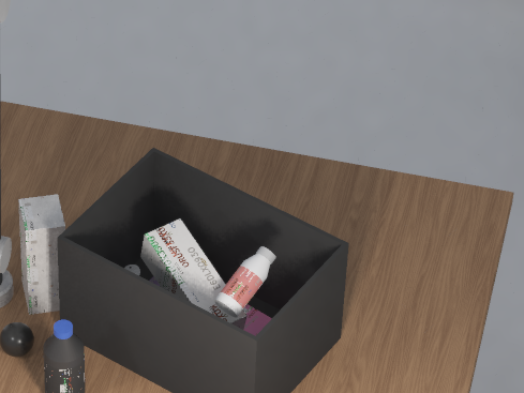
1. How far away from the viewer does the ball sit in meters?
3.98 m.
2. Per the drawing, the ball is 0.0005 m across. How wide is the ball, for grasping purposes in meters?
0.0005 m can't be right. It looks like about 0.06 m.
